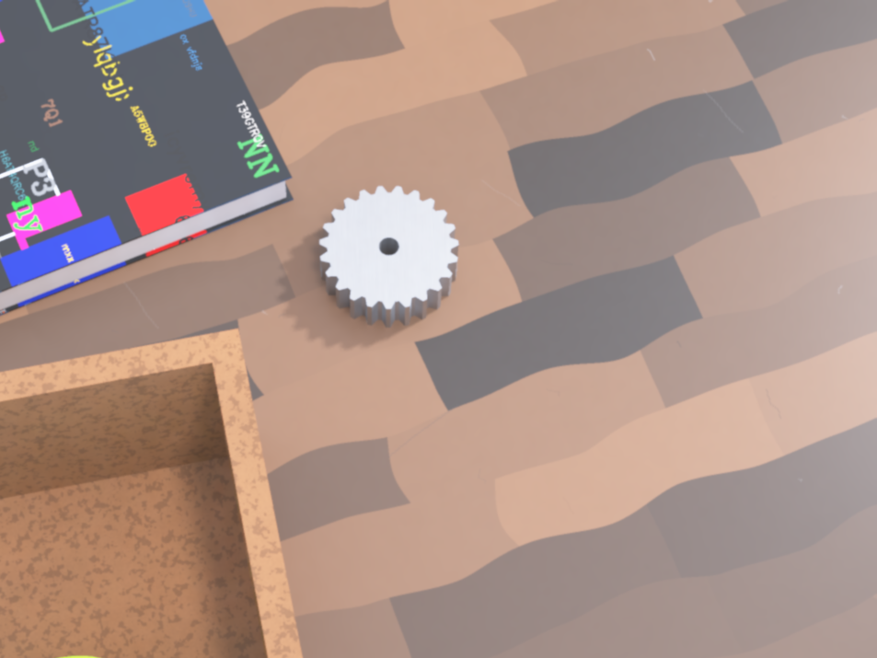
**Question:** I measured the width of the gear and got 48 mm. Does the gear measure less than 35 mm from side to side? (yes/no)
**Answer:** No

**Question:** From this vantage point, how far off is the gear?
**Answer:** 738 mm

